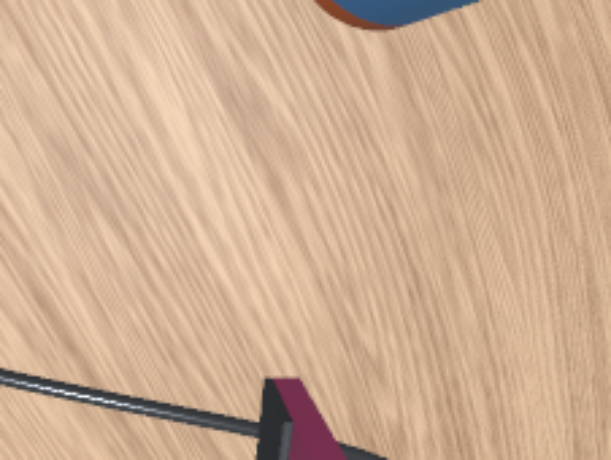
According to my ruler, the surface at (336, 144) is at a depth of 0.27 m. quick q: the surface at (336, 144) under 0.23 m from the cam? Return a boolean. false
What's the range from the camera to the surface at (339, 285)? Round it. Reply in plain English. 0.28 m.
